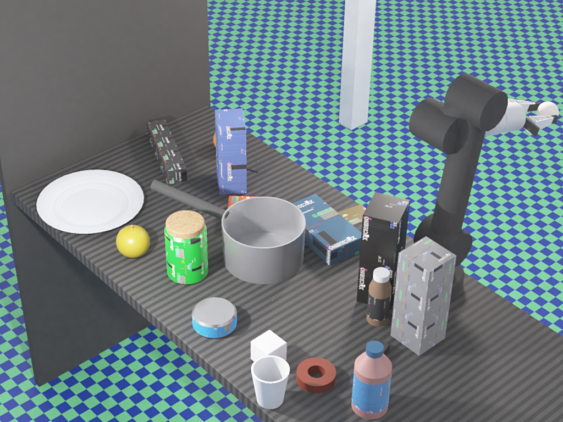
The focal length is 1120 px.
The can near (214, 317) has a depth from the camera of 2.11m.
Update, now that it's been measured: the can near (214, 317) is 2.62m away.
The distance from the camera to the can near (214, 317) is 2.62m.
